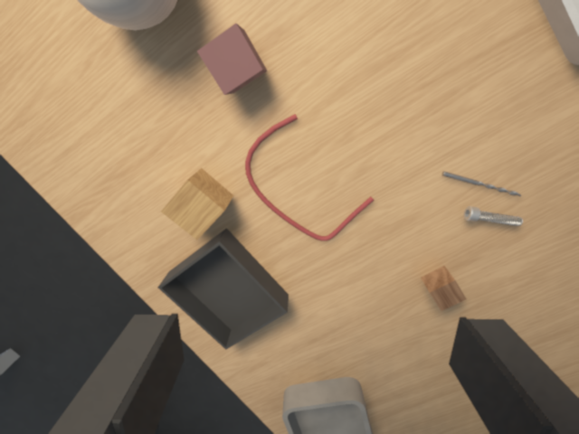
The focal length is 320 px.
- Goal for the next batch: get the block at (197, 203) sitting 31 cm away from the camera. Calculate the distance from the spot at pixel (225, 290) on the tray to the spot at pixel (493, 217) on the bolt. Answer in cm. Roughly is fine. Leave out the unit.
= 25
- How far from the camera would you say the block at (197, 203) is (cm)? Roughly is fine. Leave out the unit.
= 24
